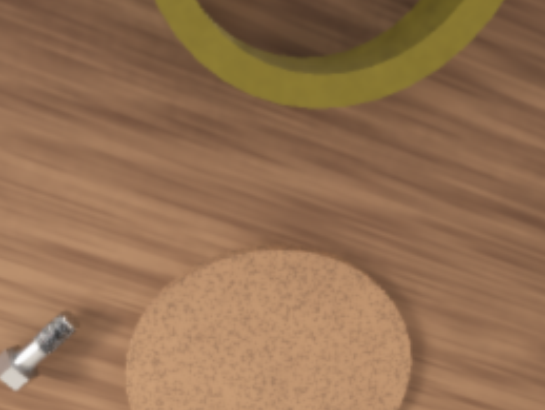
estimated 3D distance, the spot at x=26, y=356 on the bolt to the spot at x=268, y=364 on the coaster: 3.1 in.
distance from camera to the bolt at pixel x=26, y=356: 8.3 in.
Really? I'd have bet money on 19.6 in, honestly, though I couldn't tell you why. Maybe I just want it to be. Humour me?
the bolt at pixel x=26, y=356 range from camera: 8.3 in.
